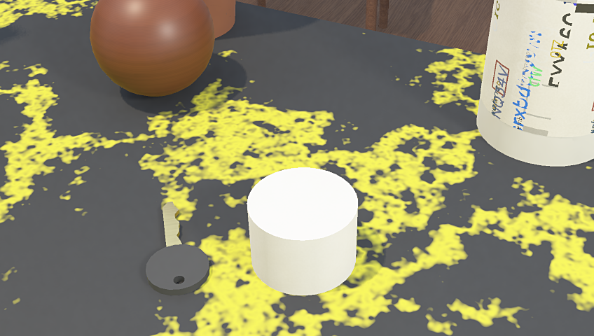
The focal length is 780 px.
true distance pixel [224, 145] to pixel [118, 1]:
7.7 centimeters.
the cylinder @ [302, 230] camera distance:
25.7 centimeters.
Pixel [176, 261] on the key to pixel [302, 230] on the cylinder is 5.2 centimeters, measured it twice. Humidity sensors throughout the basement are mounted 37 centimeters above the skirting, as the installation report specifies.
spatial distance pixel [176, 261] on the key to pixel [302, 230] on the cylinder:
5.2 centimeters.
